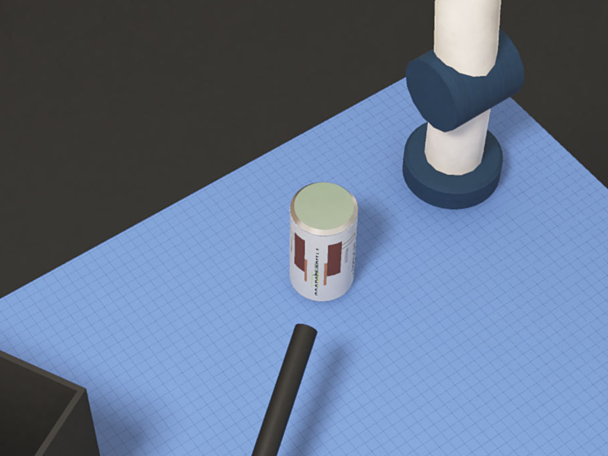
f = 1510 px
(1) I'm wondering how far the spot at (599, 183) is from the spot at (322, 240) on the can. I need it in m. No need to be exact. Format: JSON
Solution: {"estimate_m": 0.4}
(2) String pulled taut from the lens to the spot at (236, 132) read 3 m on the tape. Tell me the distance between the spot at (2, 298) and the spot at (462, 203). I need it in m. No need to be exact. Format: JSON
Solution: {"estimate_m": 0.5}
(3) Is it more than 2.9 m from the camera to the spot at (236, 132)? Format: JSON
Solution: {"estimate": true}
